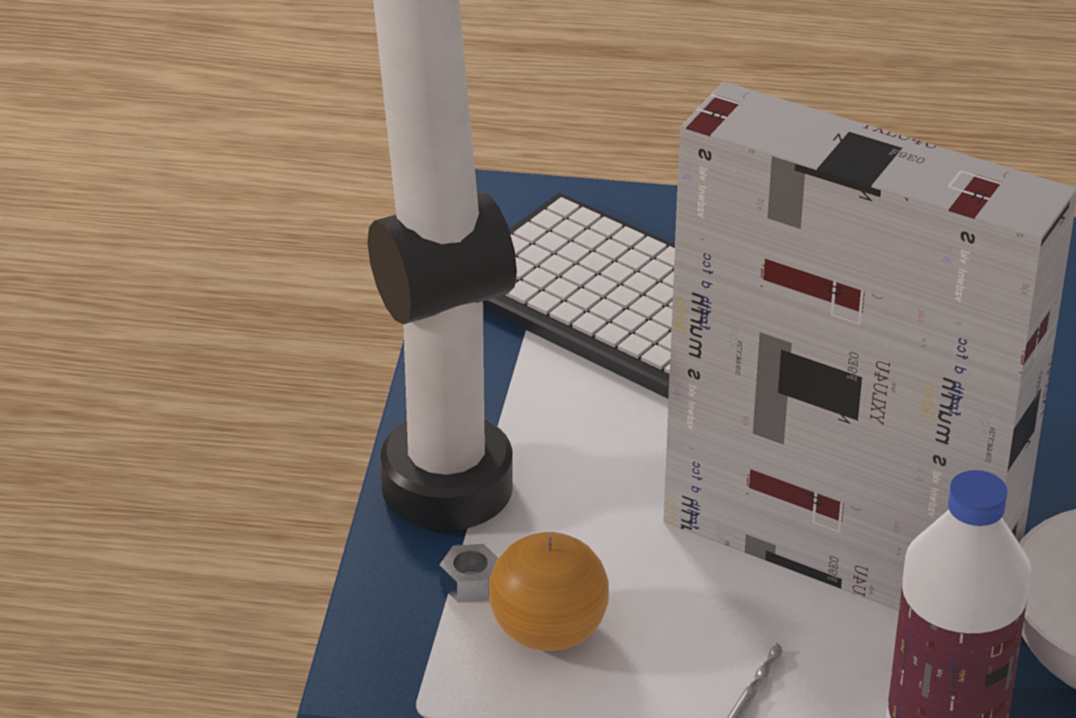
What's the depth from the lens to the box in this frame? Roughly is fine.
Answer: 150 centimetres.
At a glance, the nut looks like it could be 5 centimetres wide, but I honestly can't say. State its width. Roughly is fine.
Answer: 3 centimetres.
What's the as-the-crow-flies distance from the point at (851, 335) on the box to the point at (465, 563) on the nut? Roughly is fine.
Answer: 29 centimetres.
